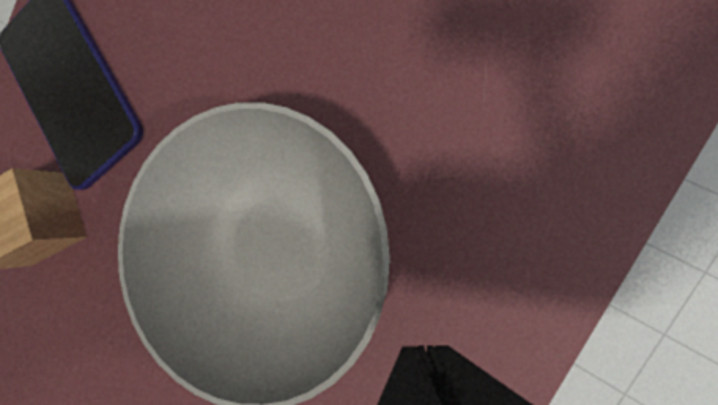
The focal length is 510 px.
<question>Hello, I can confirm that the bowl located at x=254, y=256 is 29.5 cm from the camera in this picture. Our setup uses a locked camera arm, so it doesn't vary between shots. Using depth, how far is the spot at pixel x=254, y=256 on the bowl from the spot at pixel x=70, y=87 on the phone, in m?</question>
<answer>Around 0.178m</answer>
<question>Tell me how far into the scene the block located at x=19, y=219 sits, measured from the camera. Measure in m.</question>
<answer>Around 0.298m</answer>
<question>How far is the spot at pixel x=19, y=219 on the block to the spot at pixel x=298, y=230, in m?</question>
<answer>Around 0.173m</answer>
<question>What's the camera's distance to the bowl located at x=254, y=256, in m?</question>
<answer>0.295m</answer>
